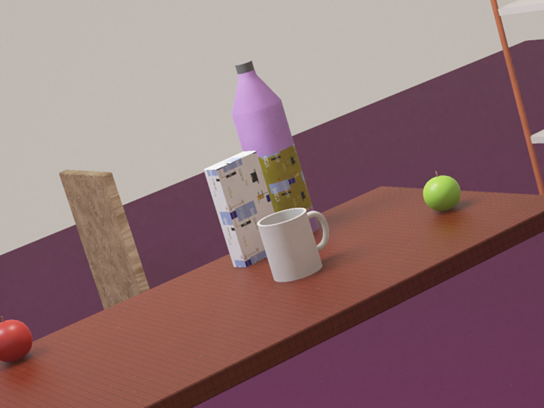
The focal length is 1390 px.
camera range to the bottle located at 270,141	2.34m
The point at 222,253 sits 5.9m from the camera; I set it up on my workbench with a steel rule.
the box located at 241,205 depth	2.47m
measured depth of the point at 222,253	5.9m
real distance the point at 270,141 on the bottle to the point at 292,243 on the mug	0.29m
